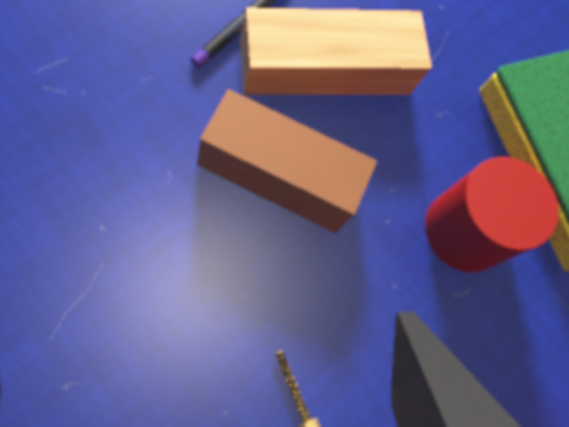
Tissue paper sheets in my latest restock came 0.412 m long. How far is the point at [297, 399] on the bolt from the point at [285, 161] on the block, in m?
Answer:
The distance is about 0.104 m.
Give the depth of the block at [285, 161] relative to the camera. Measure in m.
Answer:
It's about 0.301 m away.
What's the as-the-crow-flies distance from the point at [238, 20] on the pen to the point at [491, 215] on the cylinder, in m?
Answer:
Approximately 0.165 m.
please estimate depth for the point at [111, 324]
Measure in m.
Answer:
It's roughly 0.303 m from the lens.
